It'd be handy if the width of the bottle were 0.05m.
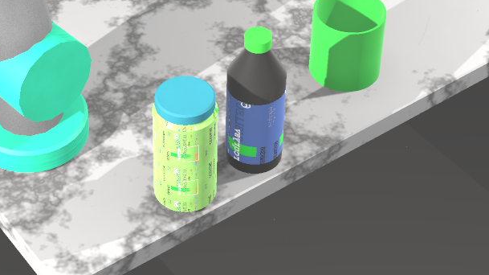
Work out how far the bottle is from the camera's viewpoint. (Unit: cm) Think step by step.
Real size ≈ 6.4 cm
Edge pixels: (227, 99), (284, 100)
Apparent size = √((284 - 227)² + (100 - 99)²) = 57 px
Focal length ≈ 1360 px
Distance = focal length · real size / apparent size = 1360 · 6.4 / 57 = 152.7 cm
